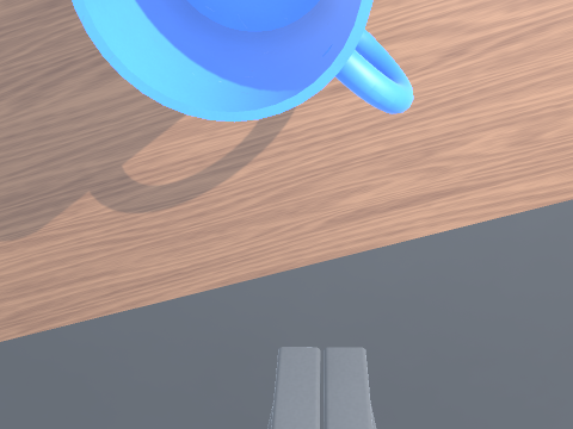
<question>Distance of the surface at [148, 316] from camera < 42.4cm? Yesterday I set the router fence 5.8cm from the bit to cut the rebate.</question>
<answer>yes</answer>
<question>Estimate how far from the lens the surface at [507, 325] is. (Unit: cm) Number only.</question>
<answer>32.7</answer>
